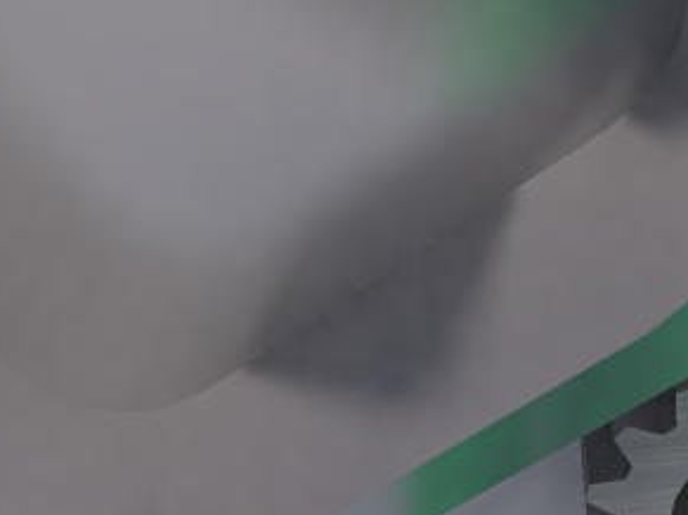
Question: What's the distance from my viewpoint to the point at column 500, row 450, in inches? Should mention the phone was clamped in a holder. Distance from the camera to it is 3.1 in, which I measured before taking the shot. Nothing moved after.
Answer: 3.1 in.

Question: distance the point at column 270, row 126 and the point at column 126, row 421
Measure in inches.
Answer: Around 1.4 in.

